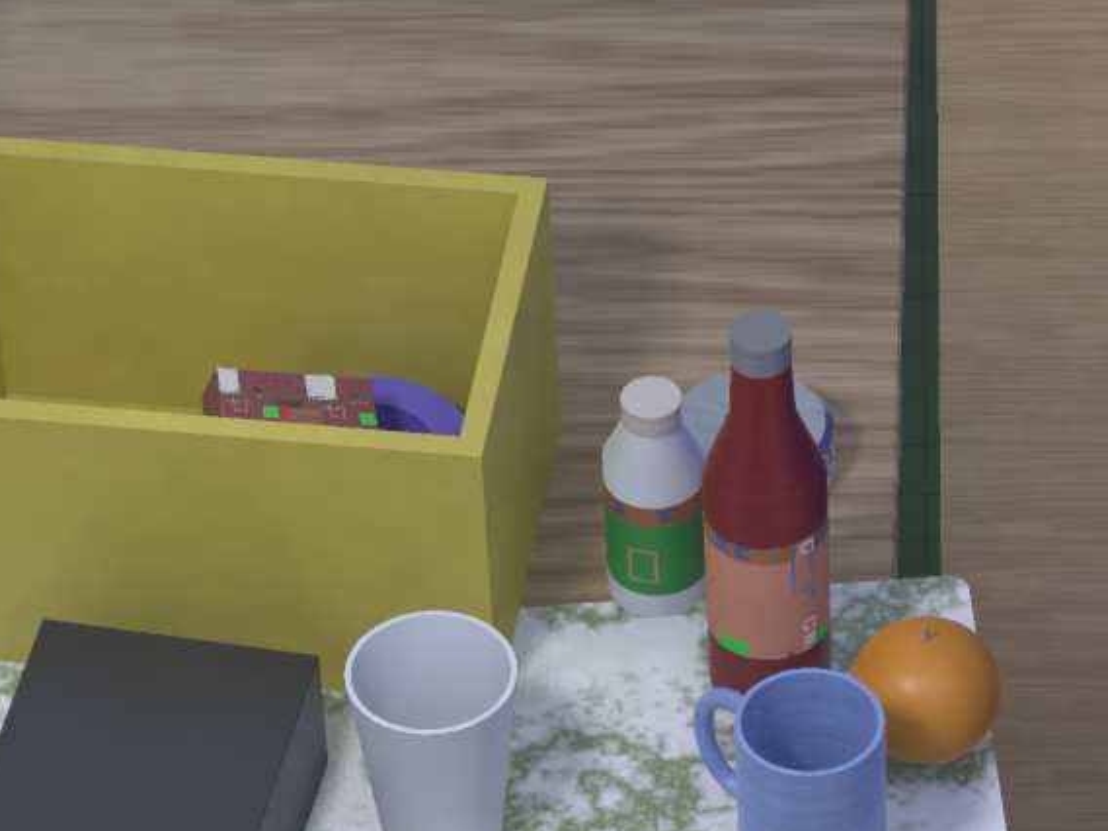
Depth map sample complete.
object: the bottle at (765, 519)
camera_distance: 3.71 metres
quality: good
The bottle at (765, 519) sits 3.71 metres from the camera.
